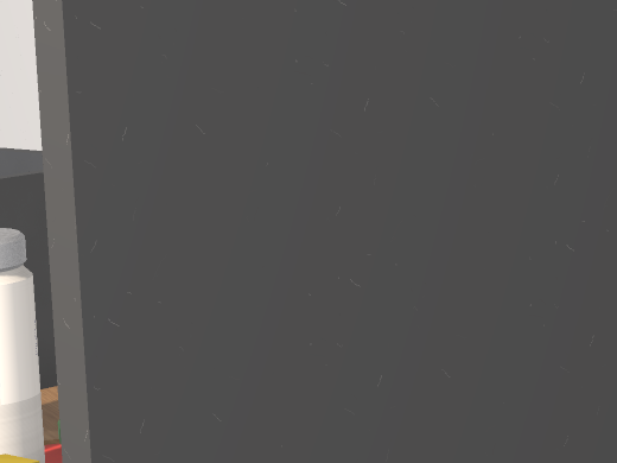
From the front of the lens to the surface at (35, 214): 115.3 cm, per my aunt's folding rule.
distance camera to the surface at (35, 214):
115.3 cm.
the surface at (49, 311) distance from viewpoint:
116.2 cm.
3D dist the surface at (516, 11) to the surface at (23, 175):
42.6 cm.
